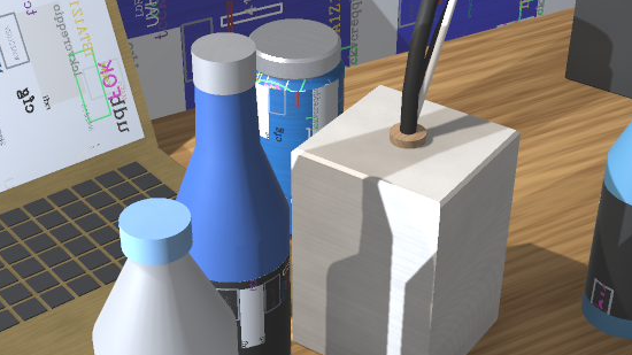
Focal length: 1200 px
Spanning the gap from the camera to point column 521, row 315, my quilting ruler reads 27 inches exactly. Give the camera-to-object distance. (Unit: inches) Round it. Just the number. 27
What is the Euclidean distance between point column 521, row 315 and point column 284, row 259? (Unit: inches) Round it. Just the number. 7
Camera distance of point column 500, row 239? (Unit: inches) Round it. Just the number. 25
